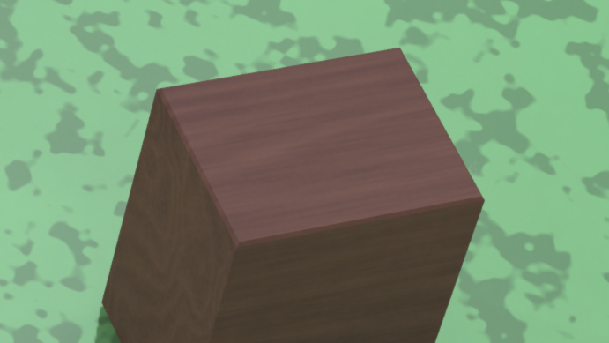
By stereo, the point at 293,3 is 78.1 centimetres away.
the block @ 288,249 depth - 67 centimetres
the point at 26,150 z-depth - 74.3 centimetres
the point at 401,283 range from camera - 69 centimetres
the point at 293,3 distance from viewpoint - 78.1 centimetres
